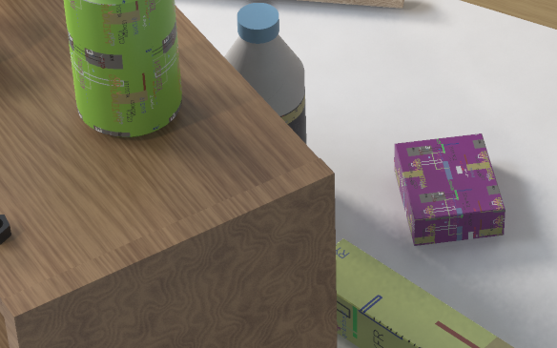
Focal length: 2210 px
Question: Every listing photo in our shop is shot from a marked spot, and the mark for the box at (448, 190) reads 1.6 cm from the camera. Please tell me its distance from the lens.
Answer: I think there's been a mix-up: it looks like 1.65 m, not 1.6 cm.

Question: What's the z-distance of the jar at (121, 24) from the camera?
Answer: about 1.25 m

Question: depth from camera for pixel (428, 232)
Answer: about 1.63 m

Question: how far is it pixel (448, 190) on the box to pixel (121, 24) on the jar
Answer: about 0.46 m

